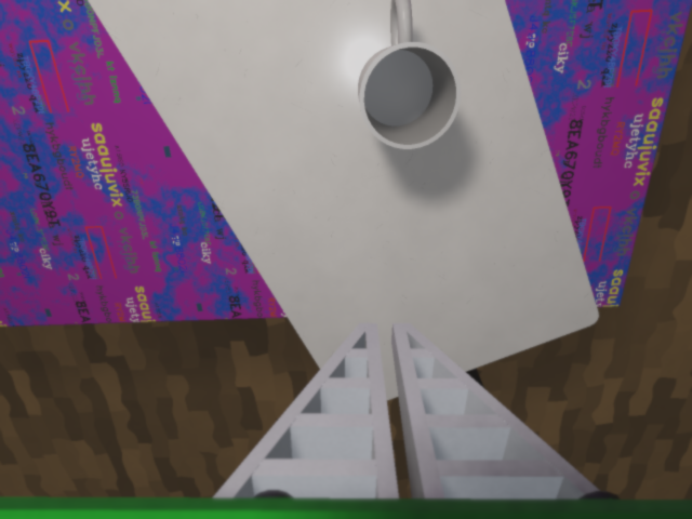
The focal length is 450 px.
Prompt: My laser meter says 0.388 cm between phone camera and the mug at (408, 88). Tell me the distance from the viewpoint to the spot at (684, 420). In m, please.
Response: ~1.36 m

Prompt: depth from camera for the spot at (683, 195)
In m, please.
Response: ~1.072 m

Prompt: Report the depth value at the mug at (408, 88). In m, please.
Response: About 0.388 m, going by the photo. Is 0.388 cm a typo?

